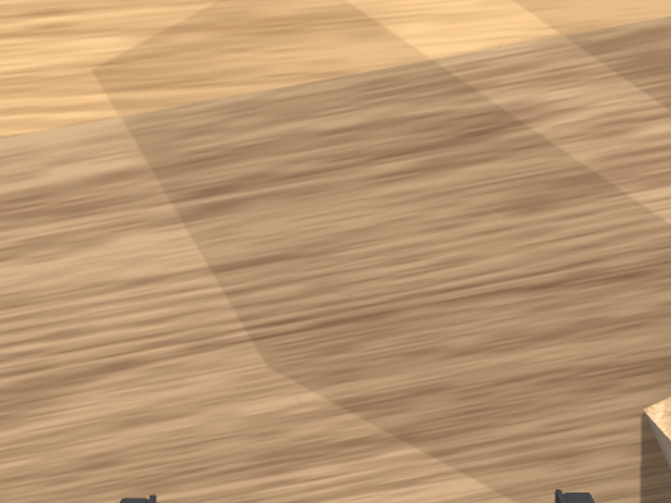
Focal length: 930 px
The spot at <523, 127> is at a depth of 15 centimetres.
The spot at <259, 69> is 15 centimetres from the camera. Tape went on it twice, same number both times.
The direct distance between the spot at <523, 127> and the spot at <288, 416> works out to 6 centimetres.
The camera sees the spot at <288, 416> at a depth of 16 centimetres.
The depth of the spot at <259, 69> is 15 centimetres.
